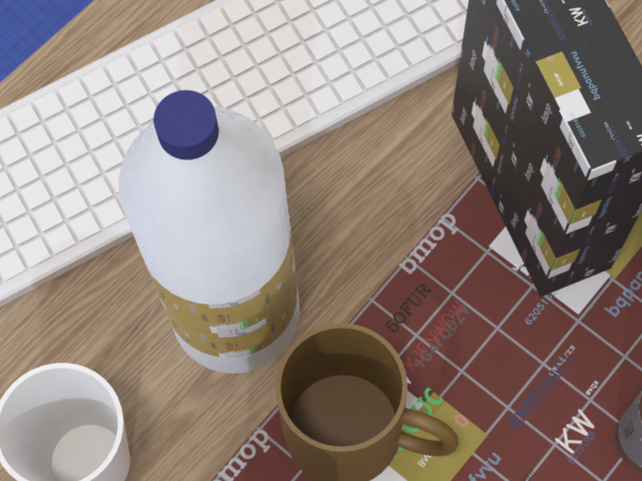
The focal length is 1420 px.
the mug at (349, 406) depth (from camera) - 944 mm.
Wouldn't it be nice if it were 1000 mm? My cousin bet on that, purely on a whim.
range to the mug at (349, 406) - 944 mm.
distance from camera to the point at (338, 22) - 1030 mm.
